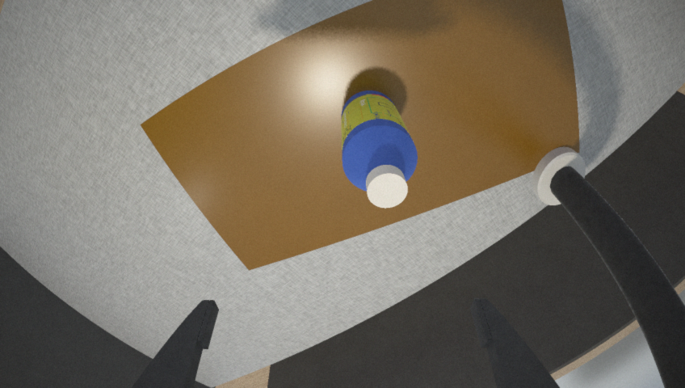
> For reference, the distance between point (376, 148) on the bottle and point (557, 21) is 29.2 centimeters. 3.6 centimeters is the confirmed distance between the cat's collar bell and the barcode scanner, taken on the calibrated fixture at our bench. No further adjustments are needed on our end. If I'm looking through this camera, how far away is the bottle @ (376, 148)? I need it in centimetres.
24.8 centimeters
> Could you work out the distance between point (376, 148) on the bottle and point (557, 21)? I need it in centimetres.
29.2 centimeters
